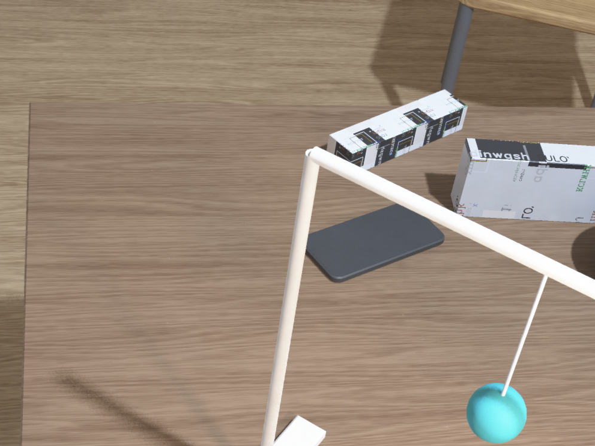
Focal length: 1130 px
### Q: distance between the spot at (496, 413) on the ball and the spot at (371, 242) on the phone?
About 47.8 cm

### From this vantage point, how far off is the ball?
About 72.9 cm

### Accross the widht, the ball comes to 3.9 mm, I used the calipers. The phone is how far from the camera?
About 119 cm

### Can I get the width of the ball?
Roughly 3.9 cm. The 3.9 mm figure must have the wrong number or unit.

